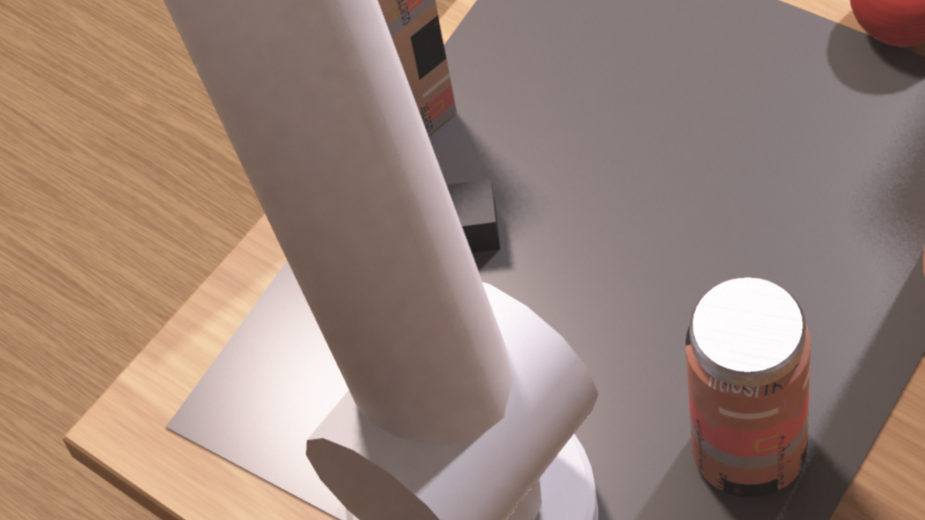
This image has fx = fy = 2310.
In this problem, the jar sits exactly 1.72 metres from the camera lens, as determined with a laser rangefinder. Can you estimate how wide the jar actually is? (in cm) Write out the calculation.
Distance: about 172.0 cm (given)
Edge pixels: (688, 386), (809, 386)
Apparent size = 809 - 688 = 121 px
Real size = distance * apparent size / focal length = 172.0 * 121 / 2310 = 9.0 cm
